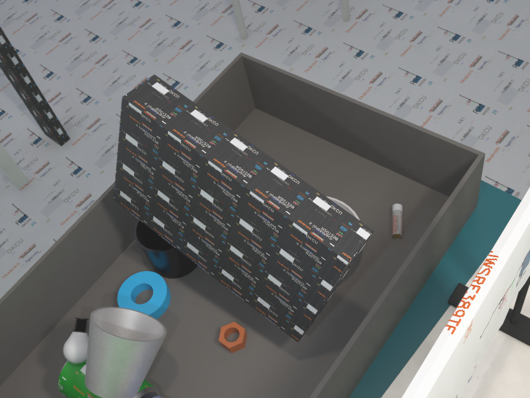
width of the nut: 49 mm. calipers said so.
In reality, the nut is 49 mm wide.
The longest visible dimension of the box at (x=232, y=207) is 401 mm.
